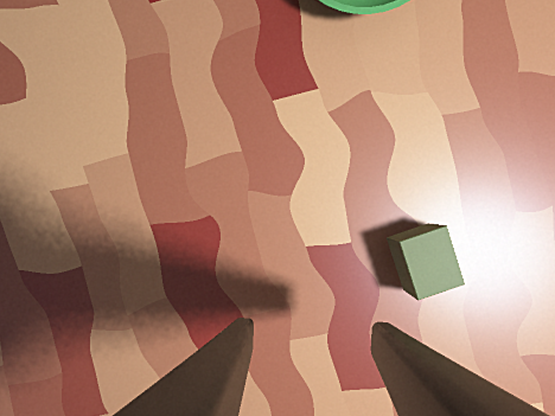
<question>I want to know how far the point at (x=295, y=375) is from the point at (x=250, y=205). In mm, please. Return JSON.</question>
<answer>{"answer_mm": 93}</answer>
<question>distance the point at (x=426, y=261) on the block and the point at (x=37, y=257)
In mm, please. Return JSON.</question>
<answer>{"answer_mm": 193}</answer>
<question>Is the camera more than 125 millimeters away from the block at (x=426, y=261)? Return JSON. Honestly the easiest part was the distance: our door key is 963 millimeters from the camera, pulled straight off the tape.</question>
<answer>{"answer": true}</answer>
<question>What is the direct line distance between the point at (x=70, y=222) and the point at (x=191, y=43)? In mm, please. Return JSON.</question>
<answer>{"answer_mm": 109}</answer>
